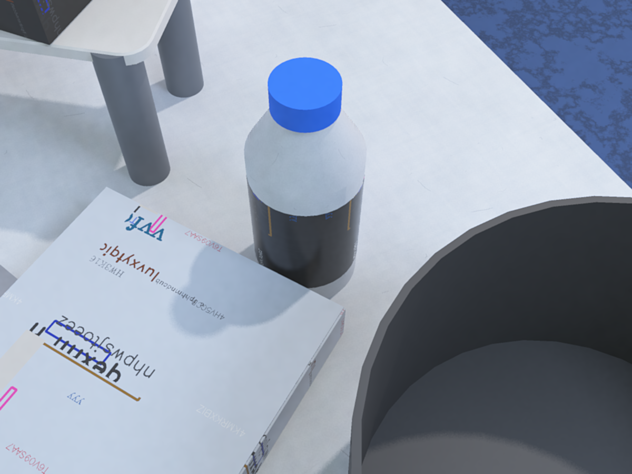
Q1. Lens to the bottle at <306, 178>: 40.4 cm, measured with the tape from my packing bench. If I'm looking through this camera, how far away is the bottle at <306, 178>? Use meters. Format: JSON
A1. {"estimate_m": 0.404}

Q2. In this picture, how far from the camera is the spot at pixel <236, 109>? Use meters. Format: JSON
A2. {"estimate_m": 0.622}

